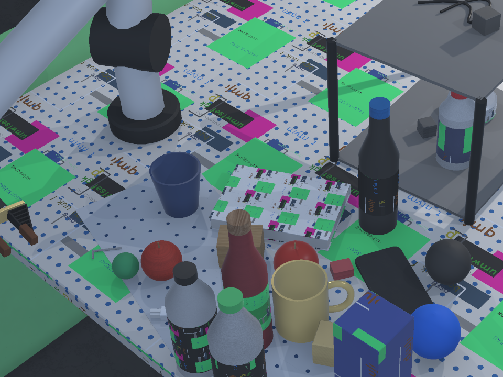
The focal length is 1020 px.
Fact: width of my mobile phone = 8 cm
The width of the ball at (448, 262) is 7 cm.
